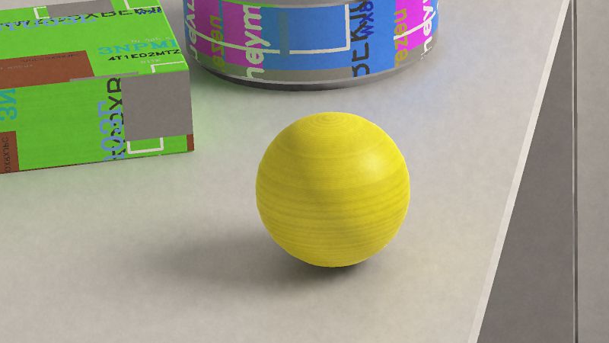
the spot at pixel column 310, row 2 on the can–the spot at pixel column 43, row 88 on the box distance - 97 mm
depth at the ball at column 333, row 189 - 725 mm
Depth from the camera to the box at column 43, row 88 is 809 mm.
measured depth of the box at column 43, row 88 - 809 mm
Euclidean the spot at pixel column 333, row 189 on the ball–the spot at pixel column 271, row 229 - 24 mm
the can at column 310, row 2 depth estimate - 854 mm
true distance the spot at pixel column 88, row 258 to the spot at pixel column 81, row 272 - 9 mm
